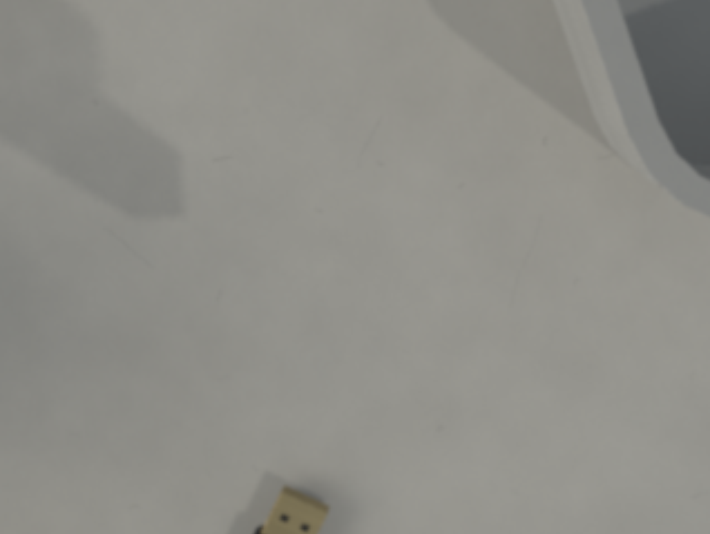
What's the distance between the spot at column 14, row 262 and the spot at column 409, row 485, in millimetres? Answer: 105 mm.
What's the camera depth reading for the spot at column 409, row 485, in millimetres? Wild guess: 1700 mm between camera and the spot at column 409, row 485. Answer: 270 mm.
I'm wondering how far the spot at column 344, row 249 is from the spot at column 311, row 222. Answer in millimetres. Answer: 10 mm.
